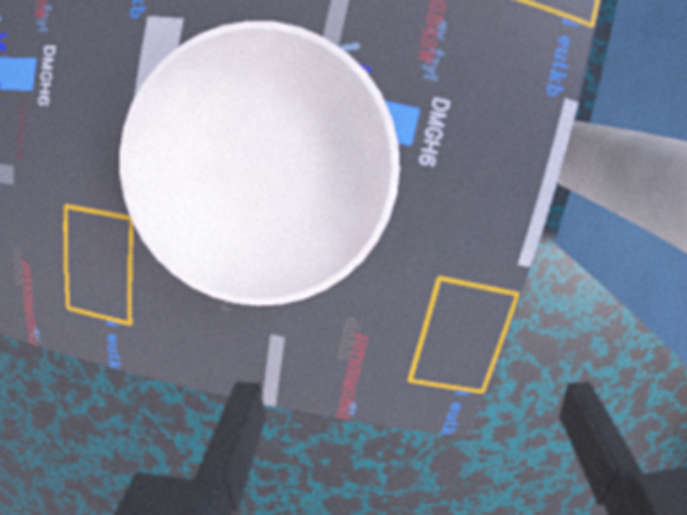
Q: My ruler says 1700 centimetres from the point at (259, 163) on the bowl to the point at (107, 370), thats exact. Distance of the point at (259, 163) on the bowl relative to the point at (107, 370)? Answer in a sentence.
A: I think there's been a mix-up: it looks like 115.7 centimetres, not 1700 centimetres.
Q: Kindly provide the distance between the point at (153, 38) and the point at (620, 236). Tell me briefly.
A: 76.8 centimetres or so.
